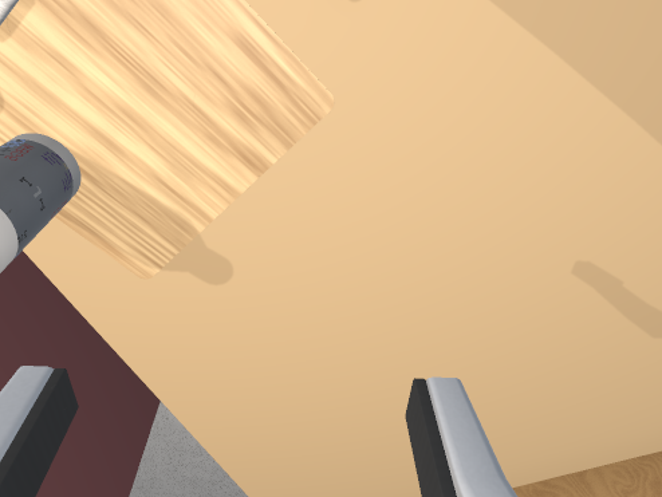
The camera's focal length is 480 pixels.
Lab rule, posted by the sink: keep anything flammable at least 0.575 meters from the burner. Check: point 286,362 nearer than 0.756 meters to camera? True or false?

true

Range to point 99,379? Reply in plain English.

Depth: 0.925 meters.

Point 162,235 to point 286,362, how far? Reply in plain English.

It comes to 0.183 meters.

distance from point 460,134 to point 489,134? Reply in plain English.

They're about 0.022 meters apart.

